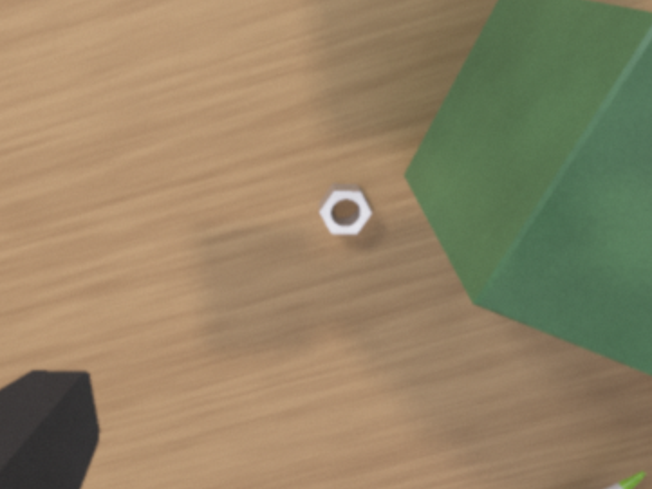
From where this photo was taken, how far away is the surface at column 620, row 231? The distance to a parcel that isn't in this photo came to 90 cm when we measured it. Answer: 11.6 cm
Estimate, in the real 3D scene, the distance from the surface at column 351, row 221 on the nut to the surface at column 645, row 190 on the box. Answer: 9.1 cm
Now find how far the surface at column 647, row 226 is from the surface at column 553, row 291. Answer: 1.9 cm
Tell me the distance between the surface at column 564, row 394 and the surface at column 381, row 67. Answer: 13.1 cm
